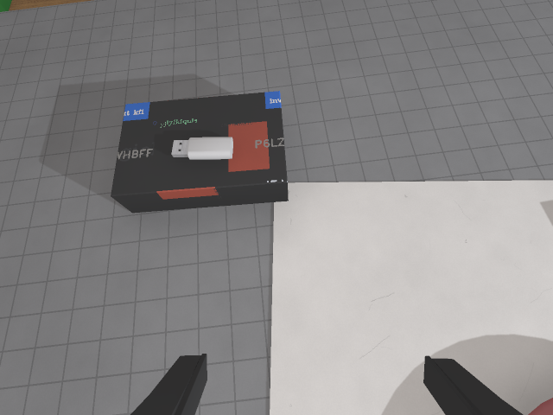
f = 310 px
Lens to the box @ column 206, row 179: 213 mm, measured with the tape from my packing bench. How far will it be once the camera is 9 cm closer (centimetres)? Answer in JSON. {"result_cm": 12.3}
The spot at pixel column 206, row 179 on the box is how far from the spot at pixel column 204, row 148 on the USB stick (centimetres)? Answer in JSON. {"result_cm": 2.1}
